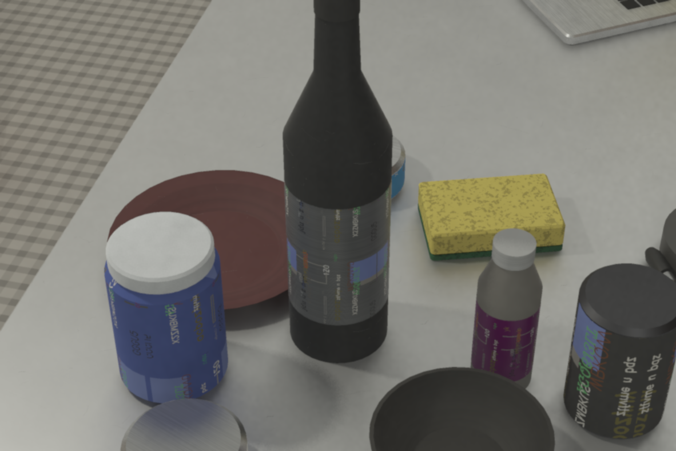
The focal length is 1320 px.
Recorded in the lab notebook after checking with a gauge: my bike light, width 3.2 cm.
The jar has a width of 7.8 cm.
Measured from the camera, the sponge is 109.9 cm away.
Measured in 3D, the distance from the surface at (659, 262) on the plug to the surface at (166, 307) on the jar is 41.2 cm.
